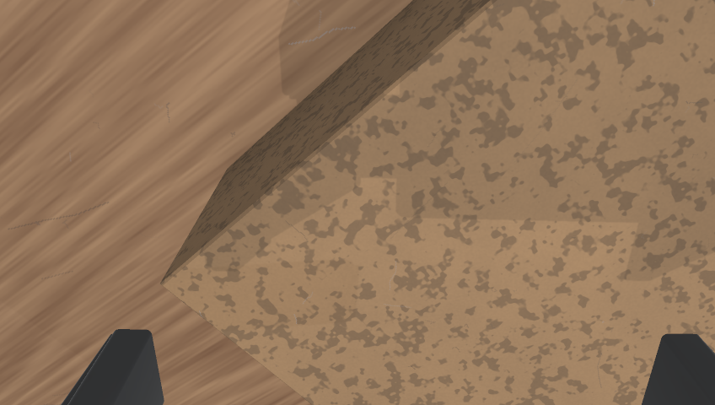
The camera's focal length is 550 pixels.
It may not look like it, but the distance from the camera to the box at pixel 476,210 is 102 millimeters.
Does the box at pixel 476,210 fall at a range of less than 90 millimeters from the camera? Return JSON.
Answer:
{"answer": false}
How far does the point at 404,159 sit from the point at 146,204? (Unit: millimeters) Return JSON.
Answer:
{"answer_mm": 104}
